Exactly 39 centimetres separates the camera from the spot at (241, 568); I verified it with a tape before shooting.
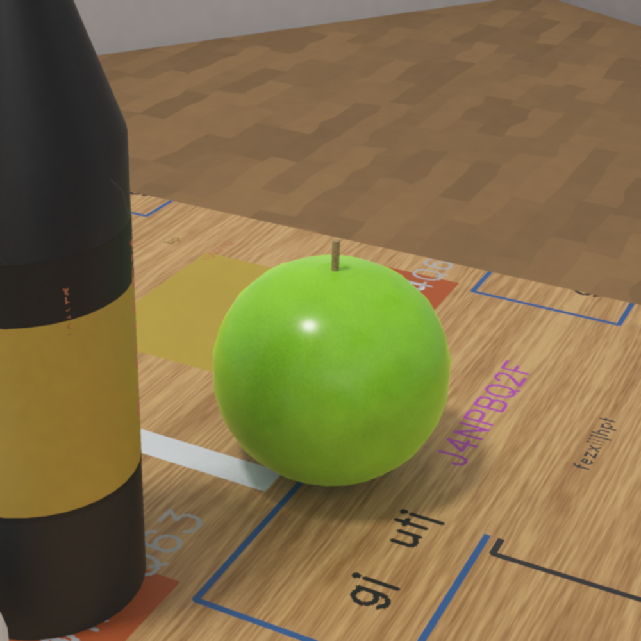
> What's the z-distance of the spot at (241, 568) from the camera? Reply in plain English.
The camera sees the spot at (241, 568) at a depth of 39 centimetres.
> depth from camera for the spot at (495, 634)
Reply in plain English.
The distance from the camera to the spot at (495, 634) is 36.6 centimetres.
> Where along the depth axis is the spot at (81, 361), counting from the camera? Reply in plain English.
The depth at the spot at (81, 361) is 32.6 centimetres.
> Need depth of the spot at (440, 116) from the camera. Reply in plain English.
The distance between the lens and the spot at (440, 116) is 273.5 centimetres.
